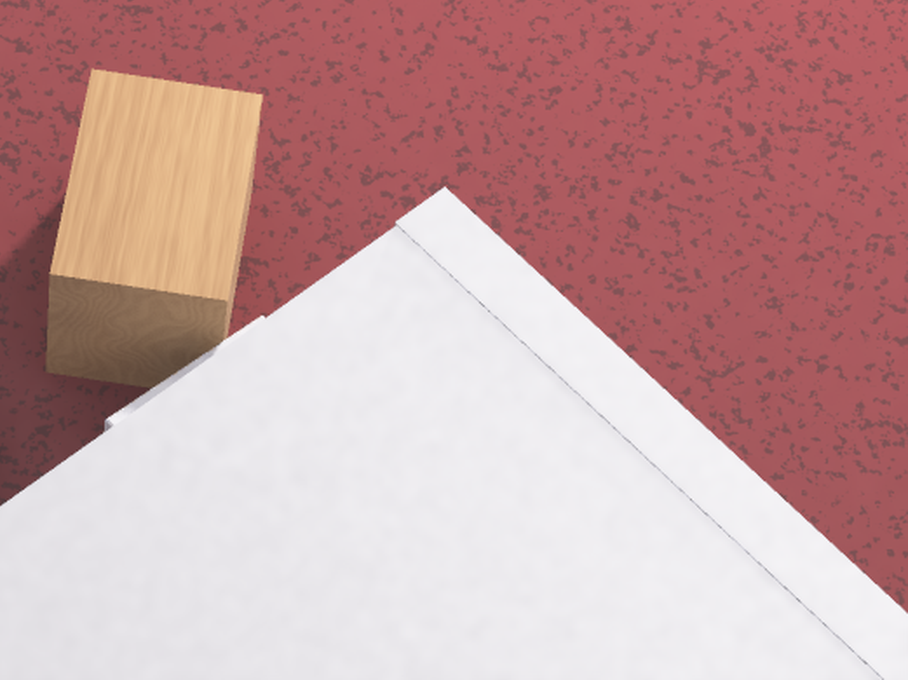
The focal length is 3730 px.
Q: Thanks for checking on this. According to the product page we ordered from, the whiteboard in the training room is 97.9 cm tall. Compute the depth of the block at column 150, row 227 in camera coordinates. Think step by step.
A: Actual span ≈ 9.9 cm
Endpoints: (126, 382), (175, 82)
Apparent span = √((175 − 126)² + (382 − 82)²) = 304 px
Distance = focal length × actual span / apparent span = 3730 × 9.9 / 304 = 121.5 cm
